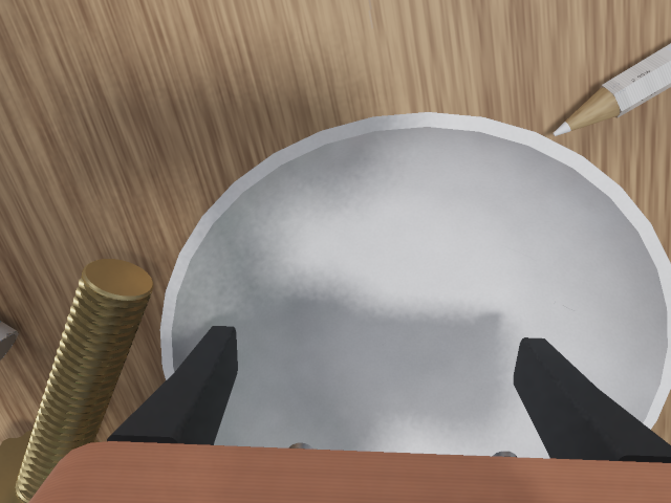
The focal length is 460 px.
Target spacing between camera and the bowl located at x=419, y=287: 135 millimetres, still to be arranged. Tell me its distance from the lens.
151 millimetres
